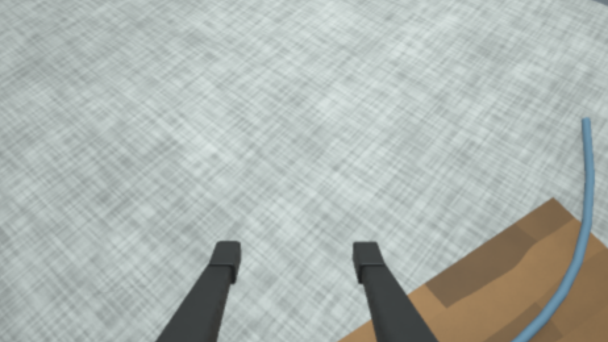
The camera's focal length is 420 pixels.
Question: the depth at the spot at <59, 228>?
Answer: 27 centimetres

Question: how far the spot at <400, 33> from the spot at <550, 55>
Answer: 12 centimetres

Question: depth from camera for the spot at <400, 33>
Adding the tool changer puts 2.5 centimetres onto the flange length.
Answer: 36.4 centimetres

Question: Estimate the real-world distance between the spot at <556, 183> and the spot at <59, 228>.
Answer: 32.8 centimetres

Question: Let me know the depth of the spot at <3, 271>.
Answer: 25.4 centimetres

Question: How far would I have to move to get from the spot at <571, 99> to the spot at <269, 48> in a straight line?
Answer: 23.8 centimetres

